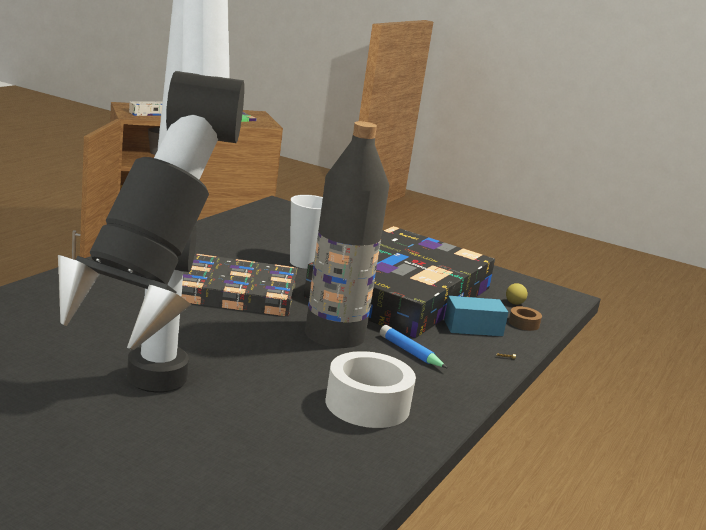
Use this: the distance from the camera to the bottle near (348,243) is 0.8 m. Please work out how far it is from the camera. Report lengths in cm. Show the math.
Depth ~ 80.0 cm (your figure)
No estimate is needed, so the answer is 80.0 cm.
